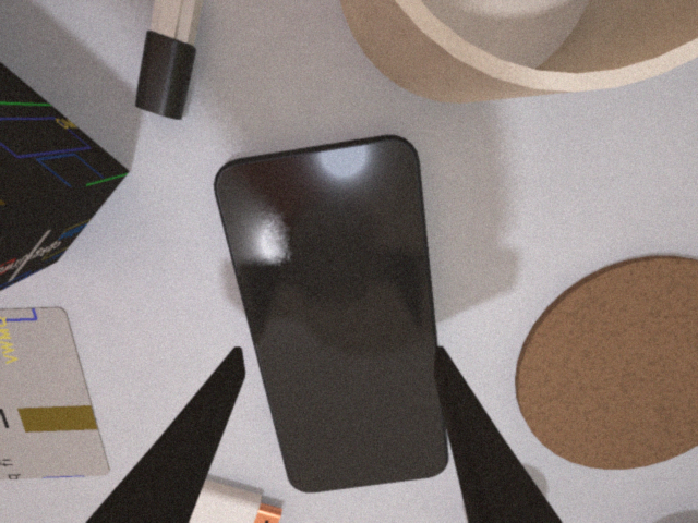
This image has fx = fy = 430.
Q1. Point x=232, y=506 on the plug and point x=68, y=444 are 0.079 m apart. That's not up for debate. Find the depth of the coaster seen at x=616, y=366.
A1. 0.18 m.

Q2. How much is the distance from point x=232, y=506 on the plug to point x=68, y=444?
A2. 0.079 m.

